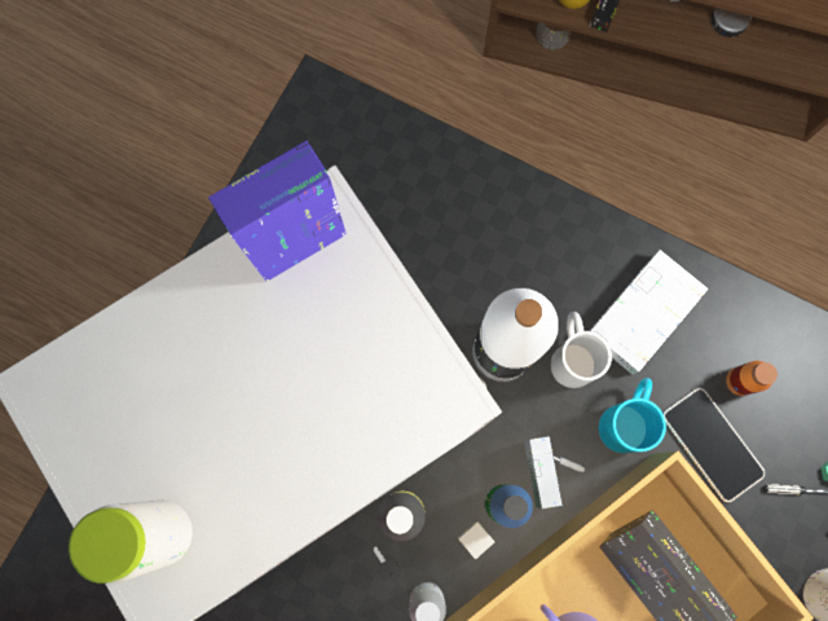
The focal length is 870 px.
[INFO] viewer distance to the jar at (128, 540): 0.659 m.
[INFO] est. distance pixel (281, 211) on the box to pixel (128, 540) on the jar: 0.28 m.
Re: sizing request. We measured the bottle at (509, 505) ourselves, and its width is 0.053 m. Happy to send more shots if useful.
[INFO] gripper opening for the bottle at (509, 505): 0.053 m.
